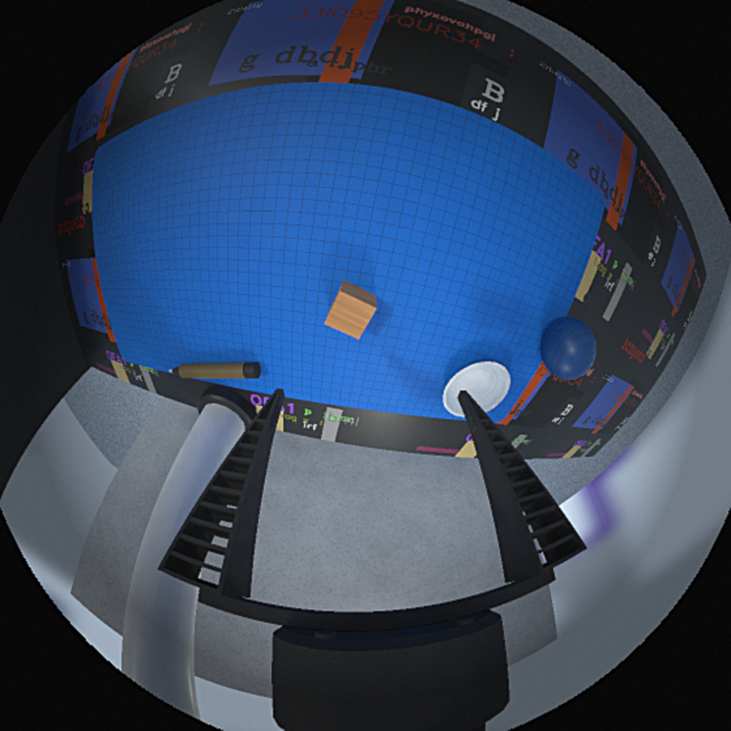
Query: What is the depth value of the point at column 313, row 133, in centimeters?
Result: 12 cm
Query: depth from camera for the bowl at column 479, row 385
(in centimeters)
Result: 26 cm
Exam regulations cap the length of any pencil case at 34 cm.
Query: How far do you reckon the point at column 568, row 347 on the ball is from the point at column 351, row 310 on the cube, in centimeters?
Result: 20 cm
